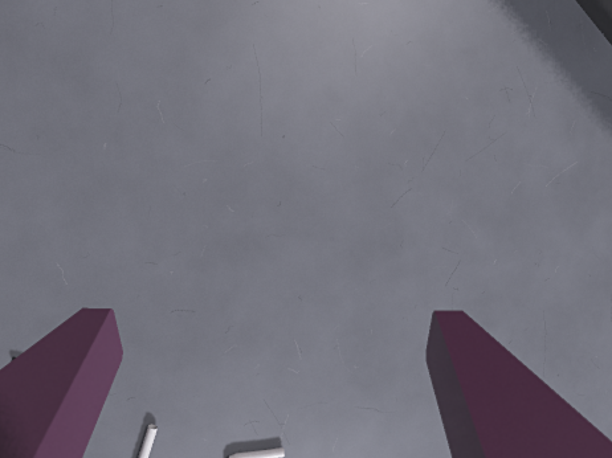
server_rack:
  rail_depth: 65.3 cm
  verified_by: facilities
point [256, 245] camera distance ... 34.5 cm.
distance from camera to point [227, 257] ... 34.1 cm.
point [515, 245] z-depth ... 40.2 cm.
